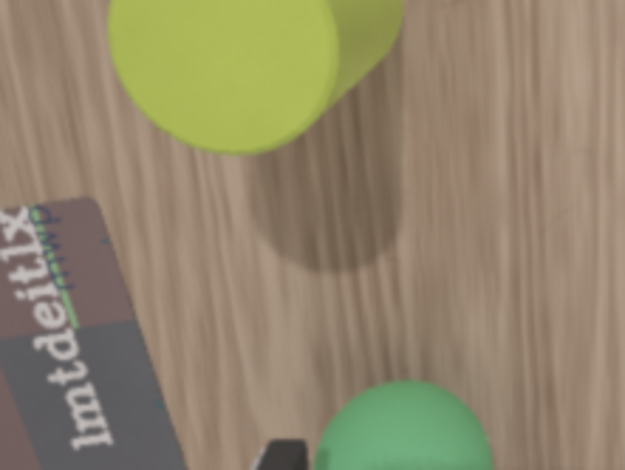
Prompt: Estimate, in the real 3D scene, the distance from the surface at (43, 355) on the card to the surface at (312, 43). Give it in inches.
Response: roughly 5.7 in

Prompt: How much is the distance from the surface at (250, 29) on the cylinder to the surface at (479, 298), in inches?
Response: Around 4.1 in, point to point.

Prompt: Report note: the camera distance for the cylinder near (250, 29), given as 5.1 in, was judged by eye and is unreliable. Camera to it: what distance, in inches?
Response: That's 5.2 in.

